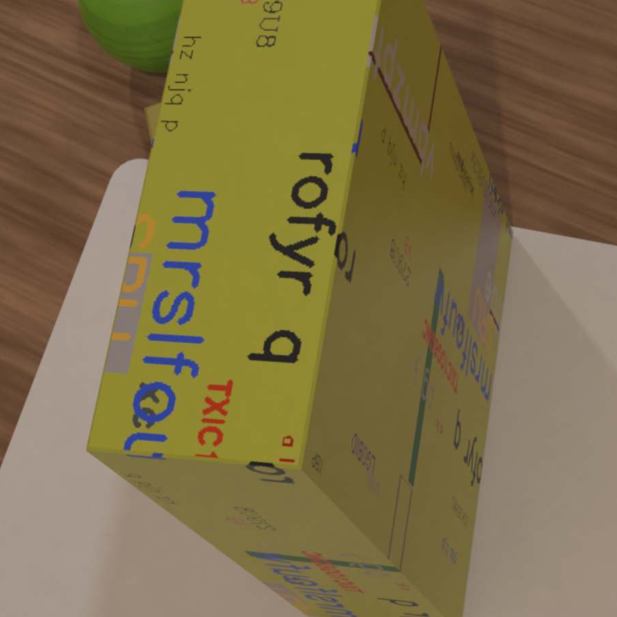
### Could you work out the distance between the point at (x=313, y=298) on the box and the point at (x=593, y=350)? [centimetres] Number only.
22

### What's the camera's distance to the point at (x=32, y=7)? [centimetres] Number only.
73.7

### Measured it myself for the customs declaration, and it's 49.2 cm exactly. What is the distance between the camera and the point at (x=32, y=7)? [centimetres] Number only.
49.2

